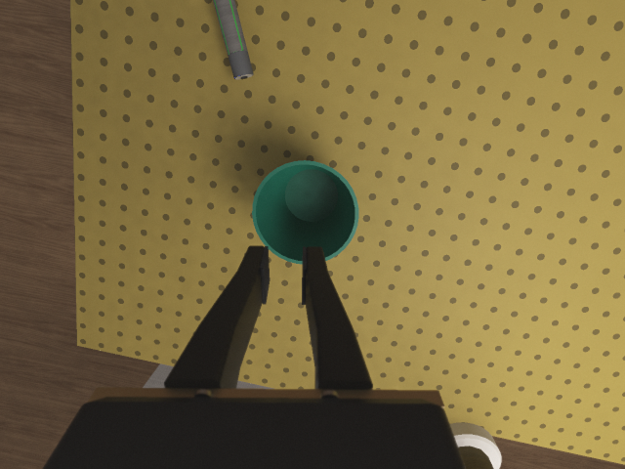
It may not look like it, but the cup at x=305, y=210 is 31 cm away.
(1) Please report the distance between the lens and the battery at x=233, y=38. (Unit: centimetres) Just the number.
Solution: 25.8
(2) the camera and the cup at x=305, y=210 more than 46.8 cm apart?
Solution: No
